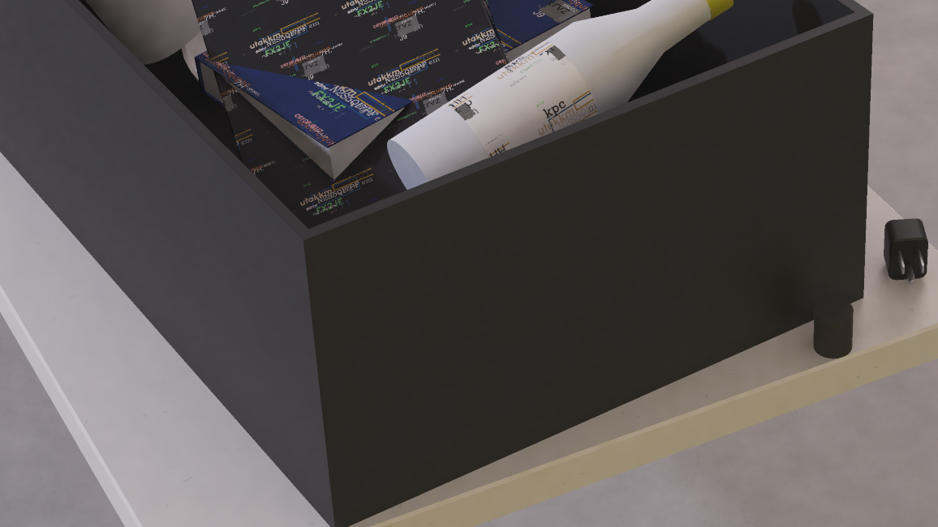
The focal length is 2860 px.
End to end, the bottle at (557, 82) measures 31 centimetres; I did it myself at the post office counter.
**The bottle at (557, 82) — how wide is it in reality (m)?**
0.07 meters

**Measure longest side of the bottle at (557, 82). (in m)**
0.31 meters

